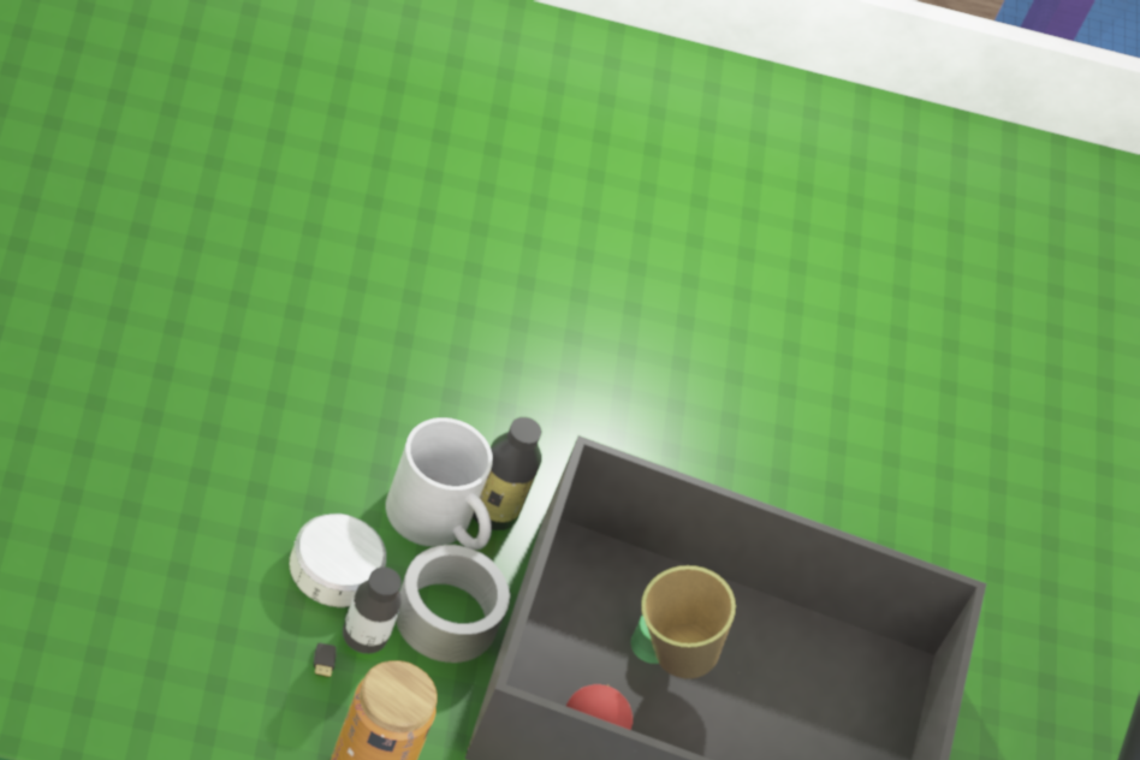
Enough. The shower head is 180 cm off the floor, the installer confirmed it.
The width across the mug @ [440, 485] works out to 9 cm.
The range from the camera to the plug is 298 cm.
